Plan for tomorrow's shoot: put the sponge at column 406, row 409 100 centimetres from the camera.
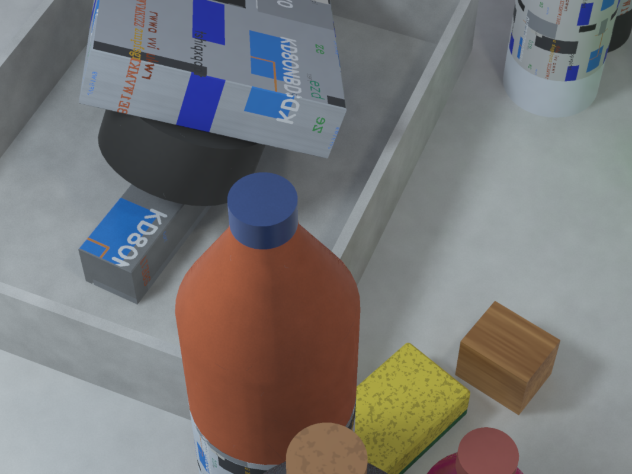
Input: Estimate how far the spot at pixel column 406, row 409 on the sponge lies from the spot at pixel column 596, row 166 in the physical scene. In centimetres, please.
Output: 27.7 cm
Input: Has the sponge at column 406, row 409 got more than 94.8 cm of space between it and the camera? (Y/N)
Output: N
